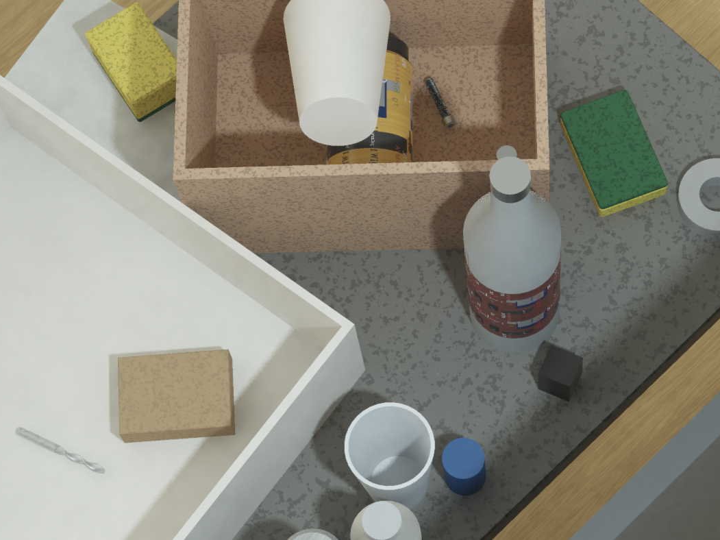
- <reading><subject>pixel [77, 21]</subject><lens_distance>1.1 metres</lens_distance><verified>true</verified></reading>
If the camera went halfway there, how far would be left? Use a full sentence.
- Going by the figure you gave, it's 0.55 metres.
